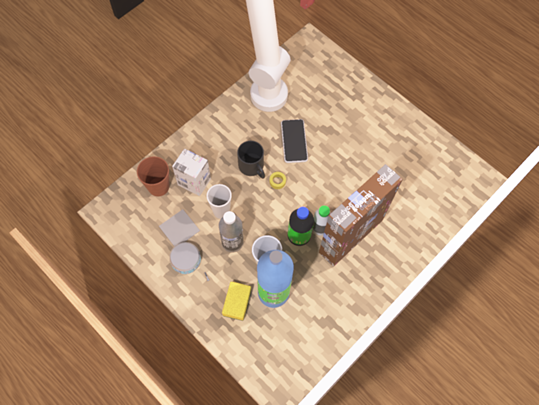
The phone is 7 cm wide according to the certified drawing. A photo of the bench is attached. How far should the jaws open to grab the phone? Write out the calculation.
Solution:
Physical span ~ 7.0 cm (from the question)
No estimate is needed, so the answer is 7.0 cm.
